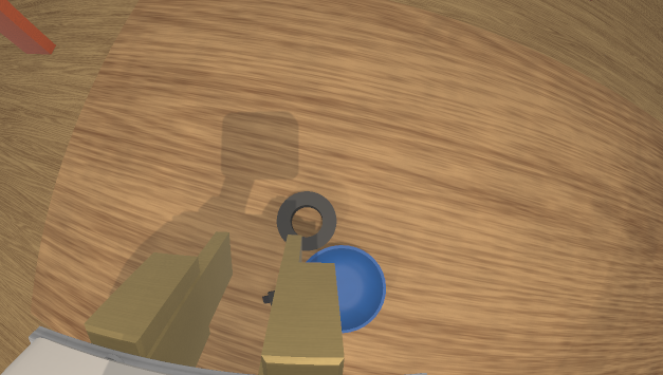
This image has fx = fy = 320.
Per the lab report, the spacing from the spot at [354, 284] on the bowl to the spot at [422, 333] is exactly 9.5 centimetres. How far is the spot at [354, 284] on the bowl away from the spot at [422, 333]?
9.5 centimetres
